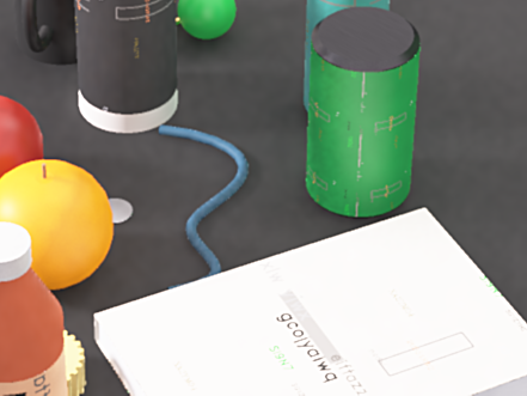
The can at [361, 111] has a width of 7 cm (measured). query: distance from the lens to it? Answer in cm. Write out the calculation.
Actual size ≈ 7.0 cm (your figure)
Opposite edges: (309, 110), (414, 114)
Size in the image = √((414 - 309)² + (114 - 110)²) = 105 px
Focal length ≈ 2170 px
Distance = focal length × actual size / size in the image = 2170 × 7.0 / 105 = 144.7 cm
